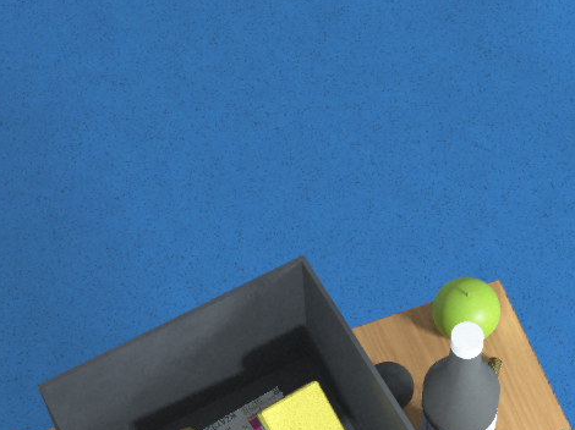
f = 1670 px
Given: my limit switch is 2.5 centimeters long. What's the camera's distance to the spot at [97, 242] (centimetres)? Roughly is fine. 300
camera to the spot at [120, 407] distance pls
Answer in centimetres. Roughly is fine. 175
